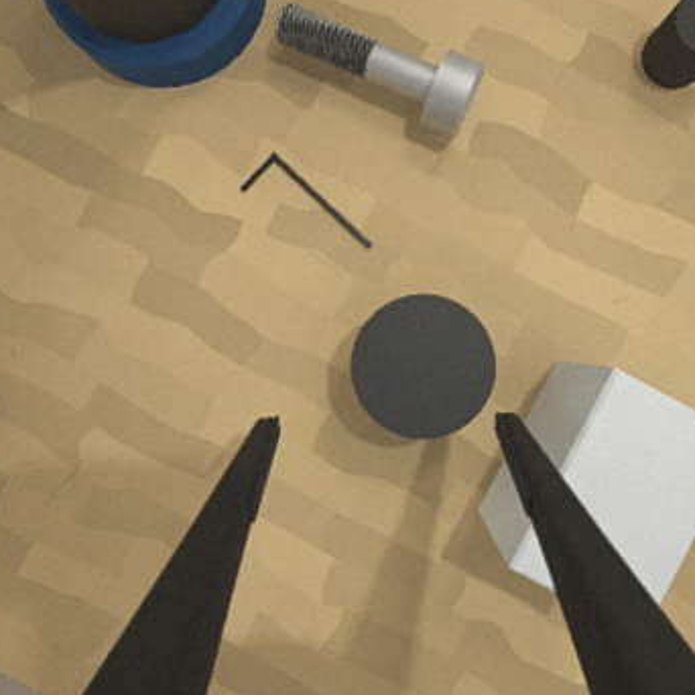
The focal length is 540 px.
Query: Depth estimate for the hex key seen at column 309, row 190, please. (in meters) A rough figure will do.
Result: The hex key seen at column 309, row 190 sits 0.23 m from the camera.
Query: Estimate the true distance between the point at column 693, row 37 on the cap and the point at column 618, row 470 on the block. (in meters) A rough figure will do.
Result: Straight-line distance, the point at column 693, row 37 on the cap to the point at column 618, row 470 on the block: 0.16 m.
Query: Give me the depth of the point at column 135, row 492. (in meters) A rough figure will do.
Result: Measured from the camera, the point at column 135, row 492 is 0.24 m away.
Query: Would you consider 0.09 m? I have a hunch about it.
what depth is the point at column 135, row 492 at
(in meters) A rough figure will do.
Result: Seen from the camera, the point at column 135, row 492 lies at a depth of 0.24 m.
